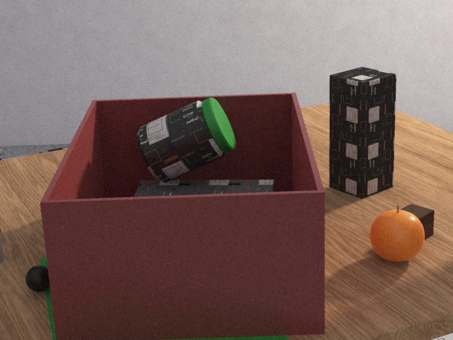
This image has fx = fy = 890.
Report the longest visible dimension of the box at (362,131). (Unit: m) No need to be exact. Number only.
0.2

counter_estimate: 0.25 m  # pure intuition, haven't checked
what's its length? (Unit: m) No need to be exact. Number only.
0.2

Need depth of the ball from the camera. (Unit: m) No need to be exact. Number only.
1.09

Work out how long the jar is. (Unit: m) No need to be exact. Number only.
0.13

